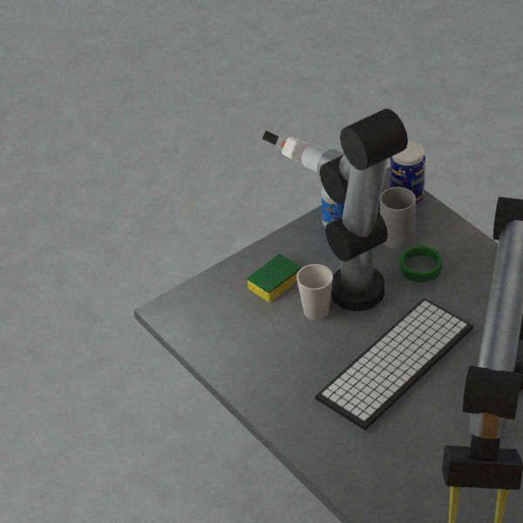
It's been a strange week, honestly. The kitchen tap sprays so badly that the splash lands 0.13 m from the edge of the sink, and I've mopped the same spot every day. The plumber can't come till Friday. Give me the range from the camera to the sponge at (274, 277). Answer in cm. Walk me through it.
Real size ≈ 11.0 cm
Edge pixels: (254, 292), (294, 263)
Size in pixels = √((294 - 254)² + (292 - 263)²) = 49 px
Focal length ≈ 1440 px
Depth = focal length · real size / size in pixels = 1440 · 11.0 / 49 = 323.3 cm
